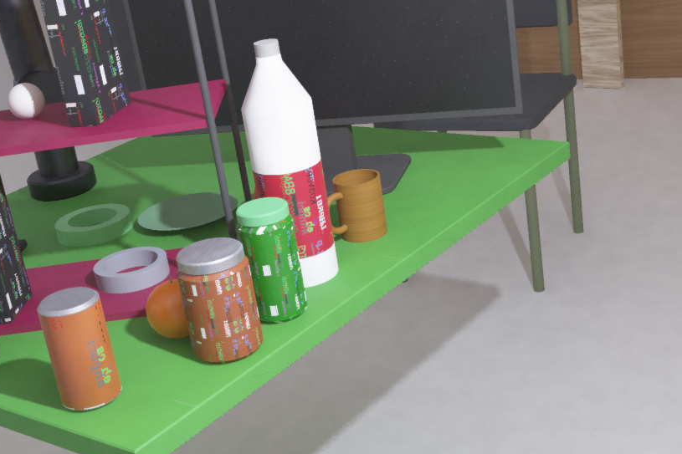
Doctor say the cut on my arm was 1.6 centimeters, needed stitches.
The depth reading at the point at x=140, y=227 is 174 centimeters.
